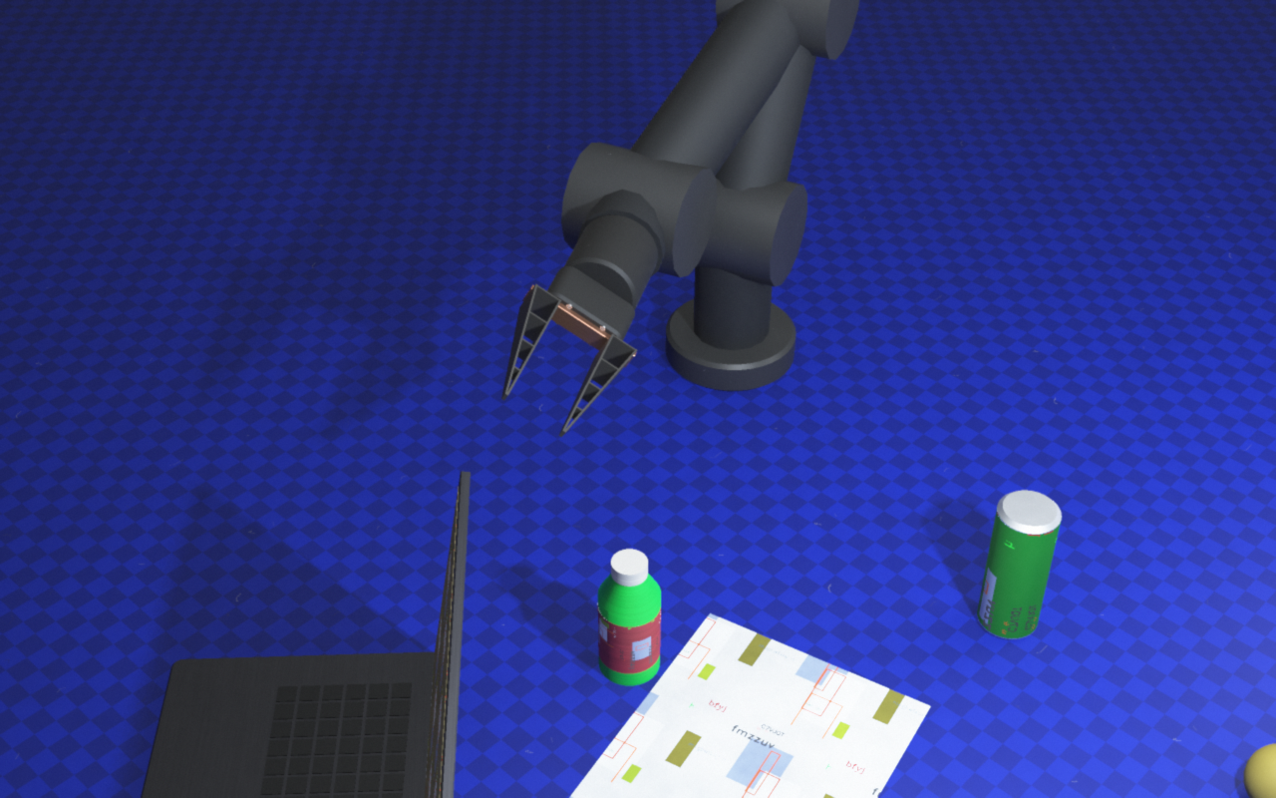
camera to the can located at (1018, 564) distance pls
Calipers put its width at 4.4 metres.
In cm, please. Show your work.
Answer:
4.4 metres can't be right, so I'll go by the picture.
Real size ≈ 5.2 cm
Edge pixels: (986, 557), (1049, 571)
Apparent size = sqrt((1049 - 986)^2 + (571 - 557)^2) = 65 px
Focal length ≈ 1640 px
Depth = focal length * real size / apparent size = 1640 * 5.2 / 65 = 131.2 cm
